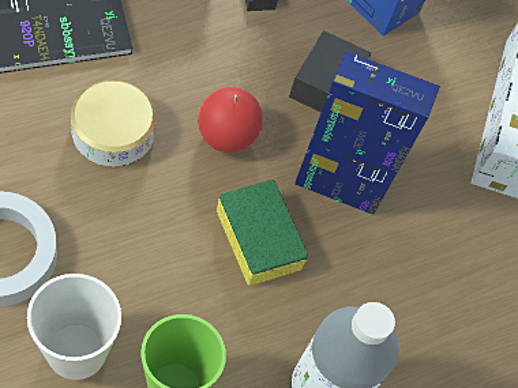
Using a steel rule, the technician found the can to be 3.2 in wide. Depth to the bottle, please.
28.6 in
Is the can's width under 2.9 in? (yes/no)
no
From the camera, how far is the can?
35.9 in
